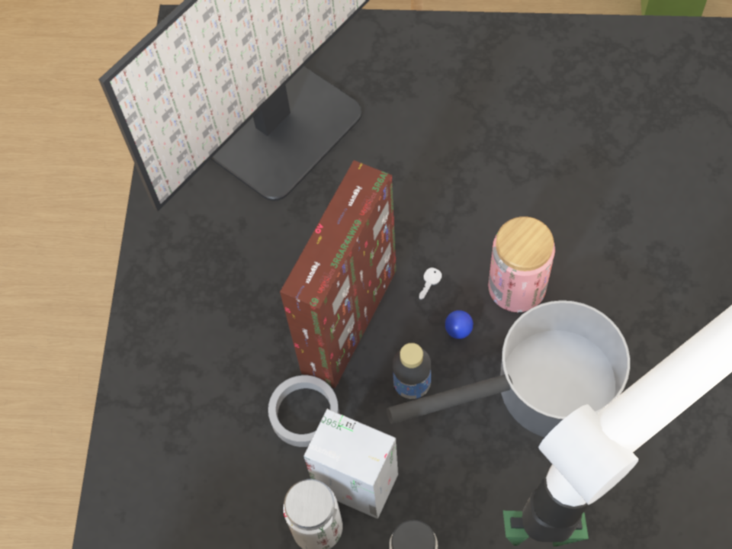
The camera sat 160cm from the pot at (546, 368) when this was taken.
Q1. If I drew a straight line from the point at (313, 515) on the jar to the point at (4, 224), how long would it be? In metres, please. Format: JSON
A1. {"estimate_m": 1.39}

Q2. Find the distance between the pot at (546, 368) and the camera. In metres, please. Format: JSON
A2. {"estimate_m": 1.6}

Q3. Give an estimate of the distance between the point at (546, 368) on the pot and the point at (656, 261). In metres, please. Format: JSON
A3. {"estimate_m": 0.23}

